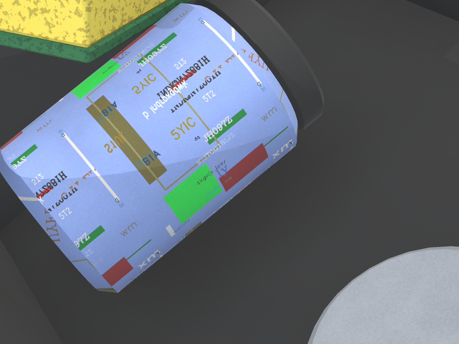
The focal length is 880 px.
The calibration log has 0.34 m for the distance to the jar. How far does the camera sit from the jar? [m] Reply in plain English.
0.34 m.
